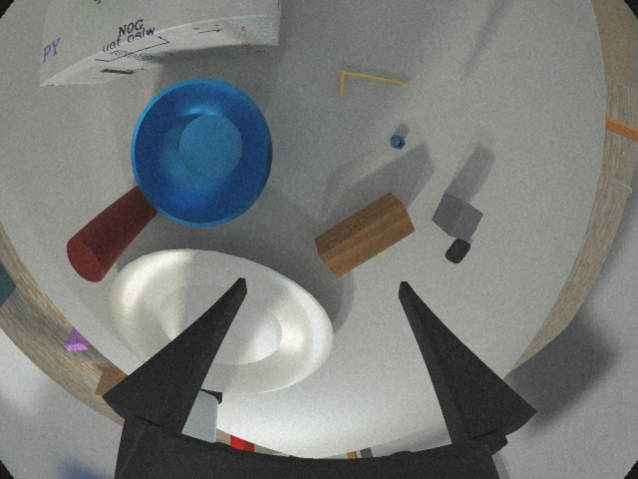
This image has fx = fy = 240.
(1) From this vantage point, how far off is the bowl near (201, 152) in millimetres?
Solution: It's 139 millimetres away.
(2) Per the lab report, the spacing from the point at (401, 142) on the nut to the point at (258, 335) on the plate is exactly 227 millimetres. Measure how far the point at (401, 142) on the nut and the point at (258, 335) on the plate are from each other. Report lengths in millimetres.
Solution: Based on your figure, 227 millimetres.
